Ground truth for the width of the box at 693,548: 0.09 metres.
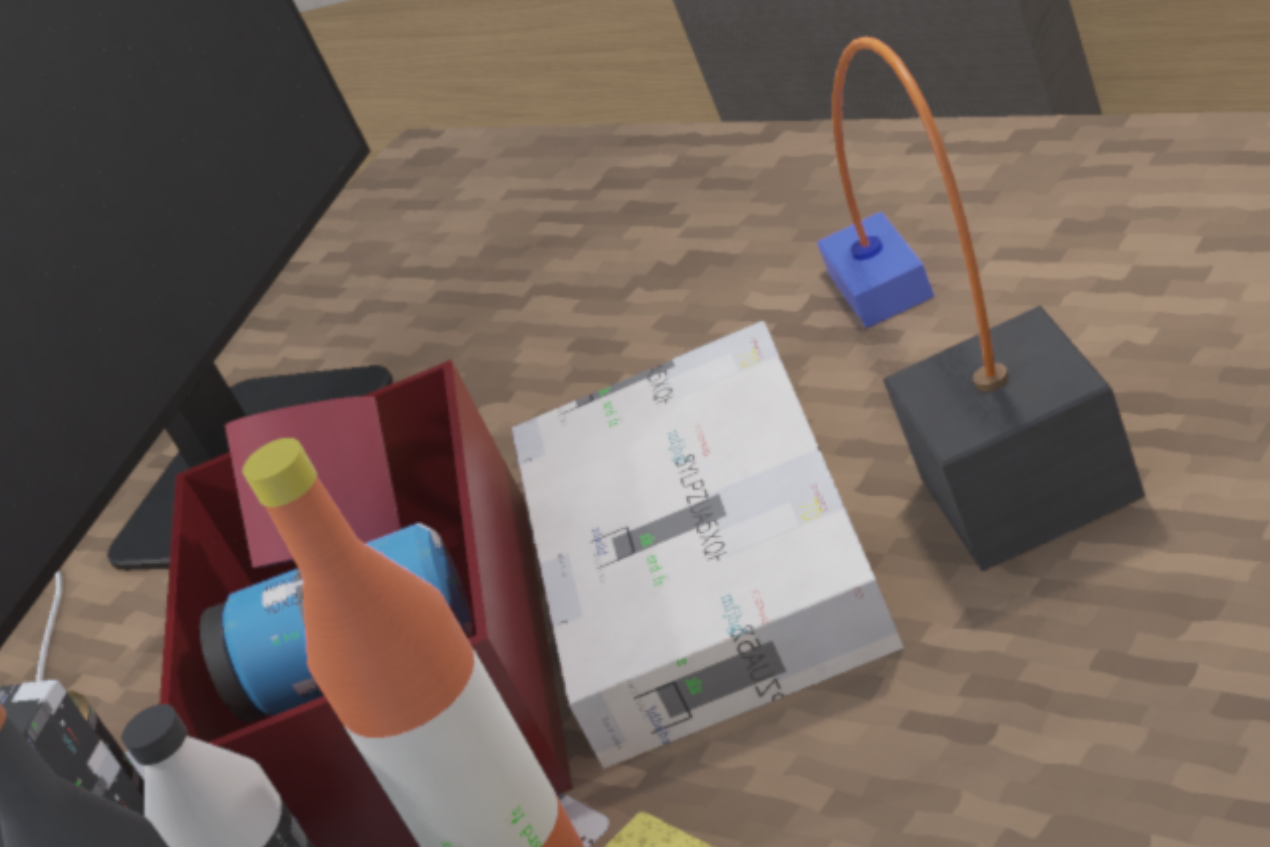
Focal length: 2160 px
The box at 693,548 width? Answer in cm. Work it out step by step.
Actual span = 9.0 cm, as given
Answer: 9.0 cm
